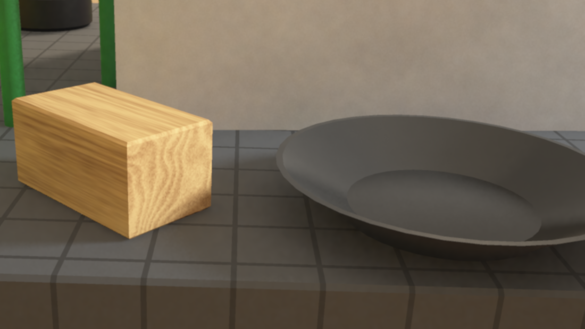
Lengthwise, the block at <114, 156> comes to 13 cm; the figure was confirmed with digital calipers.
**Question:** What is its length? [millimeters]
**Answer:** That's given as 130 mm.

